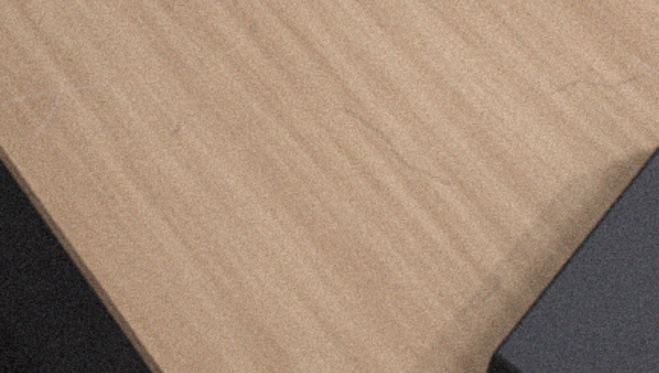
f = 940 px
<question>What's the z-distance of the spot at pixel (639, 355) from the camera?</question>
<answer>17cm.</answer>
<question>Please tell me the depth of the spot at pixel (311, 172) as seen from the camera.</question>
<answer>22.2cm.</answer>
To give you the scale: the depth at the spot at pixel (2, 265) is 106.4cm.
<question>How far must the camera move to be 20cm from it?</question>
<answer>86.4cm.</answer>
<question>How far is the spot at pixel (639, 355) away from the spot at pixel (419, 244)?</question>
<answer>5.9cm.</answer>
